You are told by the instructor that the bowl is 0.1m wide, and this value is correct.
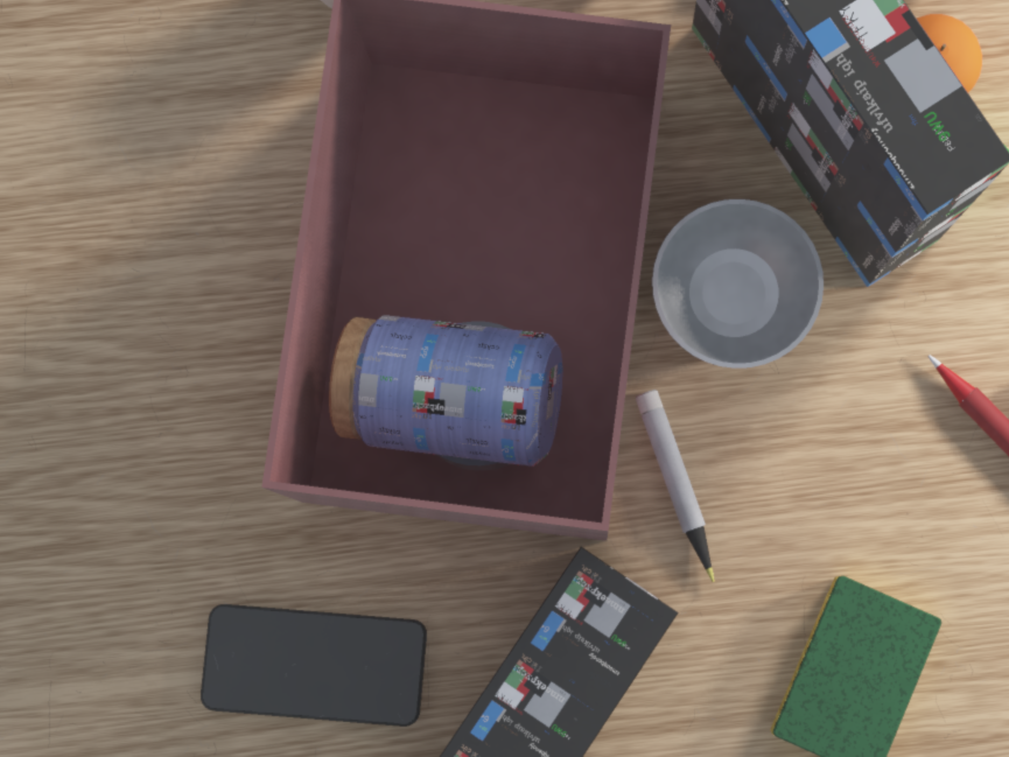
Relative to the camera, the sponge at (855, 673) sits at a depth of 1.2m.
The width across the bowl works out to 0.1m.
